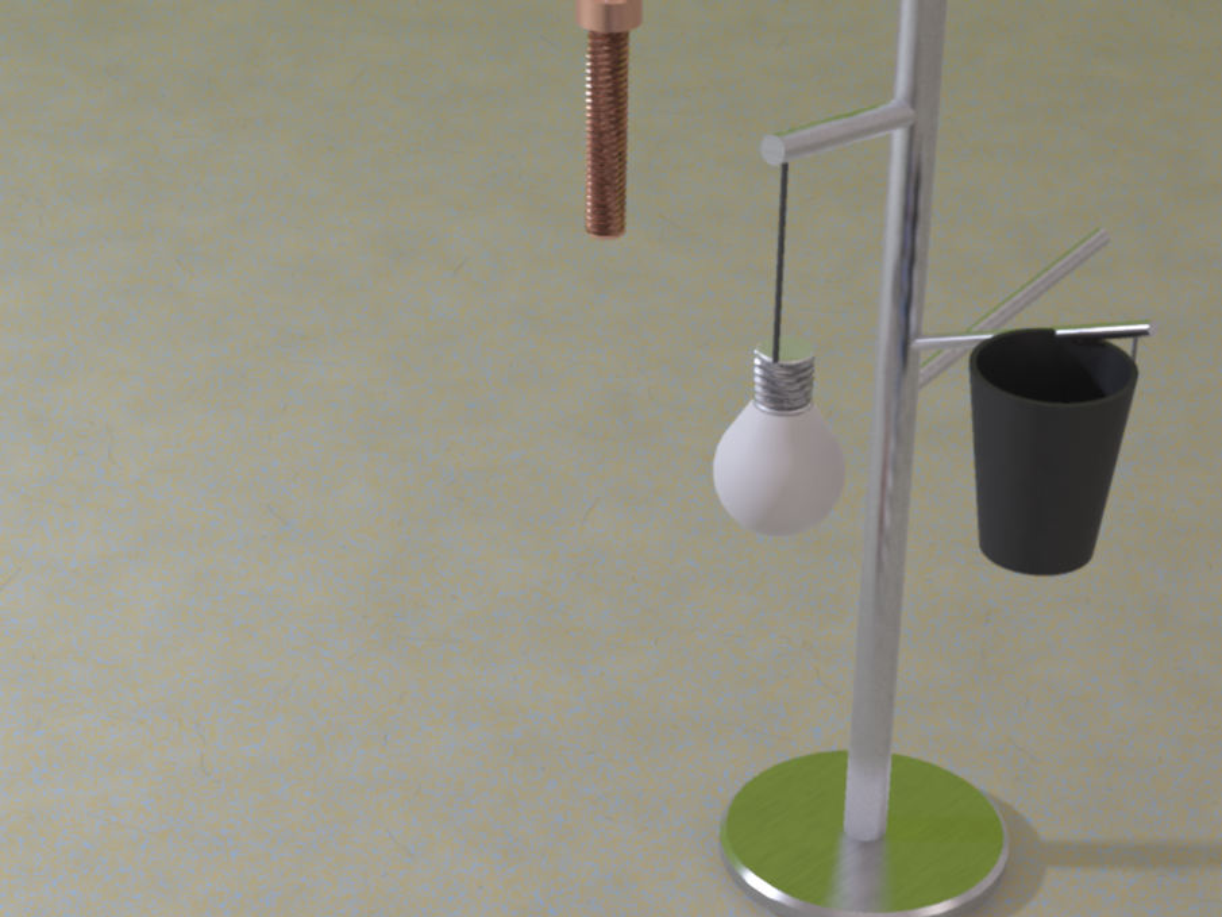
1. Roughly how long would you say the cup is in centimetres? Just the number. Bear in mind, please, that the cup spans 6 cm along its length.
6
